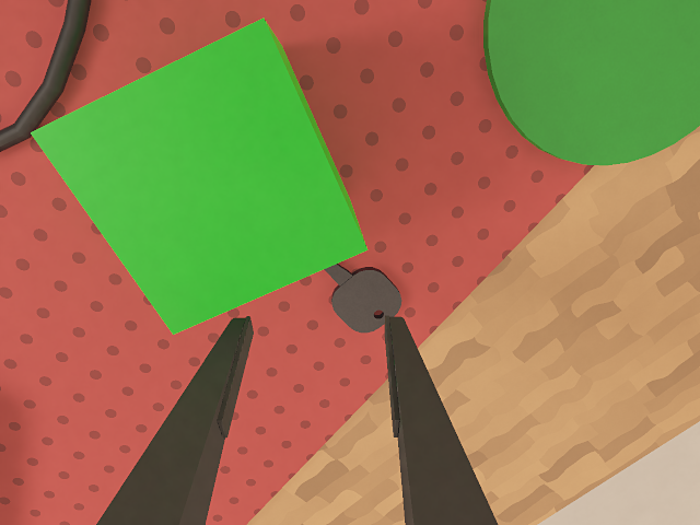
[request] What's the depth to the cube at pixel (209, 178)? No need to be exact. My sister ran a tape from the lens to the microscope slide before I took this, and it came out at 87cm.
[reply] 9cm
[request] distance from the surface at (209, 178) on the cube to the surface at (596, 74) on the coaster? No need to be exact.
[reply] 13cm
